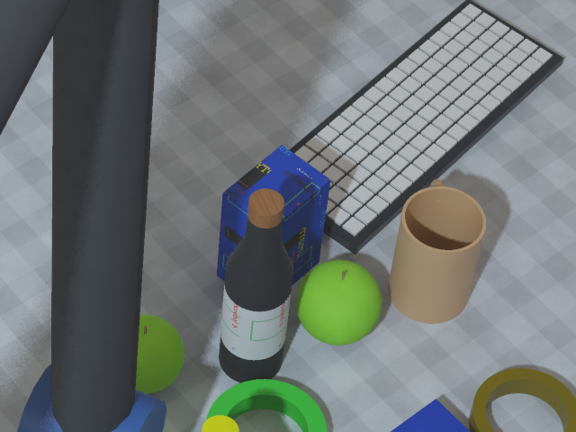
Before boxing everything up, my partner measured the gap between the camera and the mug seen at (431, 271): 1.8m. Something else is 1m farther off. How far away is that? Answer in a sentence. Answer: That comes to 2.8m.
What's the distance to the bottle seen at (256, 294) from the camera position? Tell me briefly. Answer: Depth: 1.69m.
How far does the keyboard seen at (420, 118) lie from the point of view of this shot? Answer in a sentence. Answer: The depth is 2.01m.
